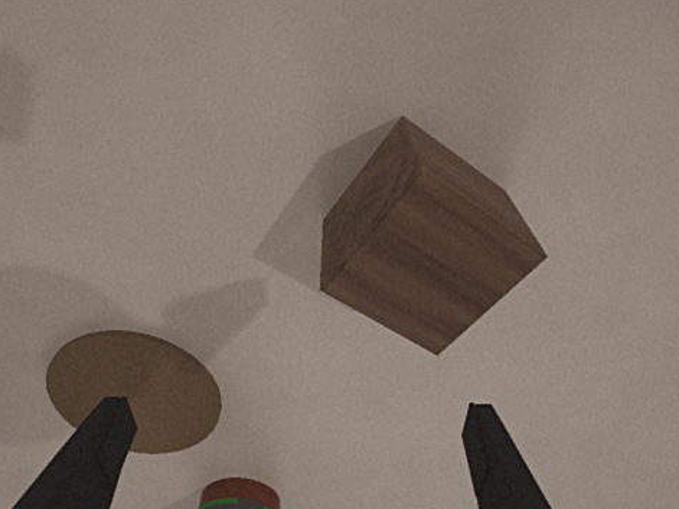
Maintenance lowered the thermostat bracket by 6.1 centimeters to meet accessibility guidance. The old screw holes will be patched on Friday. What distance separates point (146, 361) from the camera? ~26.1 centimeters
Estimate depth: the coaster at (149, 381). ~26.9 centimeters
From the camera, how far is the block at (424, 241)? ~16.6 centimeters
